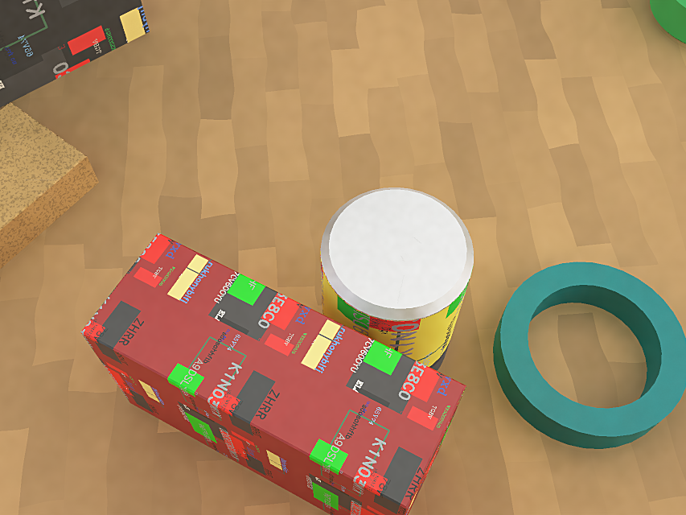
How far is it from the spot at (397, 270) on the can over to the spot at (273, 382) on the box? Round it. Approx. 0.08 m
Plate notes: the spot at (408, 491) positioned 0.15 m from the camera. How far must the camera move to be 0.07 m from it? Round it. 0.08 m
